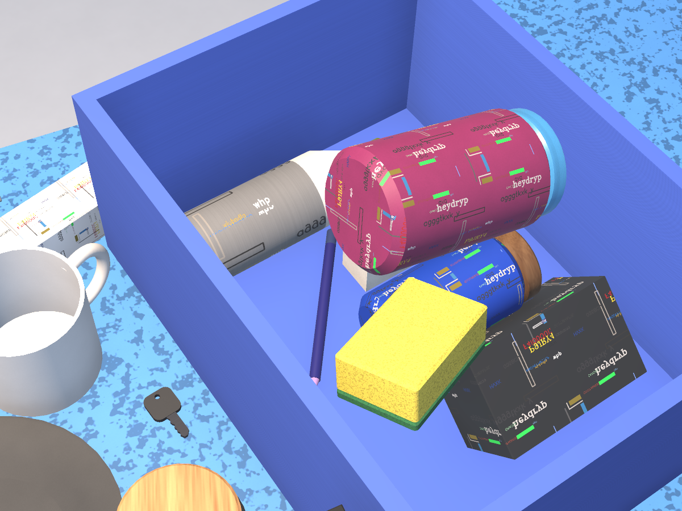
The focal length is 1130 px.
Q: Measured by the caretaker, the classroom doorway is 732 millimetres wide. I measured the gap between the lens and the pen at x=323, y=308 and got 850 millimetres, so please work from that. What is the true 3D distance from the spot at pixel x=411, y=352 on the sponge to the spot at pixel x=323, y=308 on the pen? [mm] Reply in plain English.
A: Going straight from the spot at pixel x=411, y=352 on the sponge to the spot at pixel x=323, y=308 on the pen covers 210 millimetres.
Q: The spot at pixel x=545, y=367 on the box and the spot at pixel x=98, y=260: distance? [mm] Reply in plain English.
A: The direct distance between the spot at pixel x=545, y=367 on the box and the spot at pixel x=98, y=260 works out to 331 millimetres.
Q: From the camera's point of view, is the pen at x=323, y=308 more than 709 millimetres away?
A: yes
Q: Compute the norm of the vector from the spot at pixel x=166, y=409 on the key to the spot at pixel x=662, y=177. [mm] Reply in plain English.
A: Taking depth into account, the spot at pixel x=166, y=409 on the key and the spot at pixel x=662, y=177 are 378 millimetres apart.
